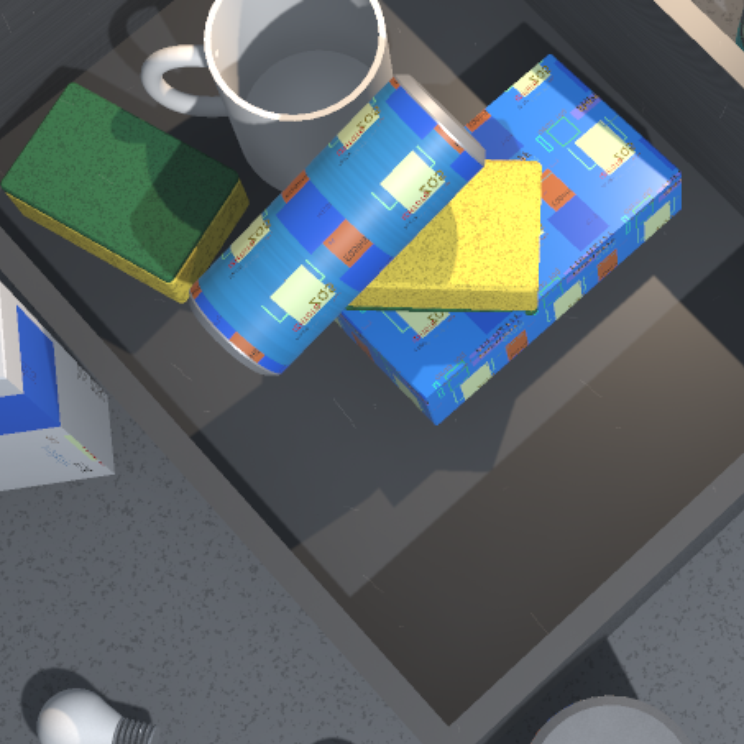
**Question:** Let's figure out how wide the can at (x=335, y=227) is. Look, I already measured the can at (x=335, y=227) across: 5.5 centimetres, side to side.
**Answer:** 5.5 centimetres

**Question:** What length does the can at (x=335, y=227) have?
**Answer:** 14.3 centimetres

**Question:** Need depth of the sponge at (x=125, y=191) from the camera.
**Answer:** 85.7 centimetres

